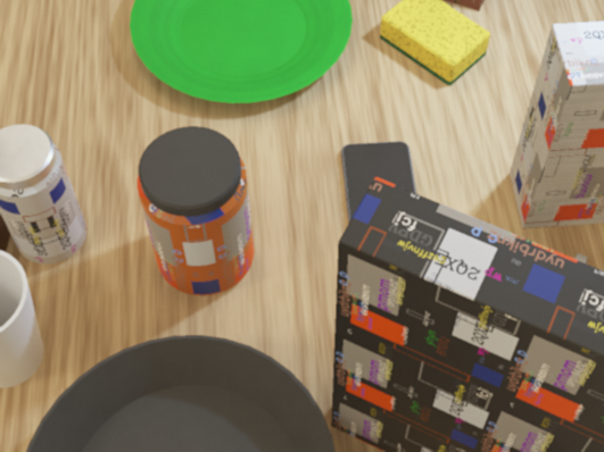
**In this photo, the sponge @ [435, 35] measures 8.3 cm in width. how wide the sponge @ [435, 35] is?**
8.3 cm

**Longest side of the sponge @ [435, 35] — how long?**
about 12.4 cm

